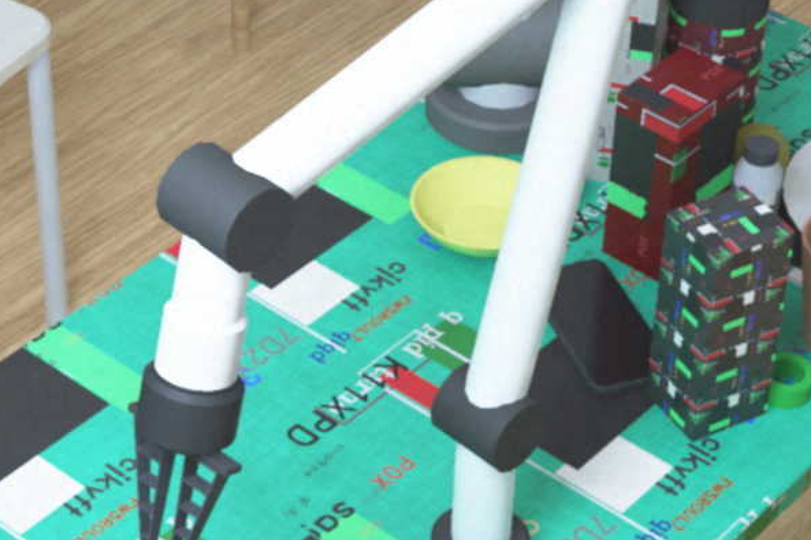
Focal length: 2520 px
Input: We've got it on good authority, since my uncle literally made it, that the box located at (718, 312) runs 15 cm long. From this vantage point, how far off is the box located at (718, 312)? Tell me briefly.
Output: The depth at the box located at (718, 312) is 141 cm.
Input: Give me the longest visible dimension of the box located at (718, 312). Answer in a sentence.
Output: The overall length of the box located at (718, 312) works out to 15 cm.
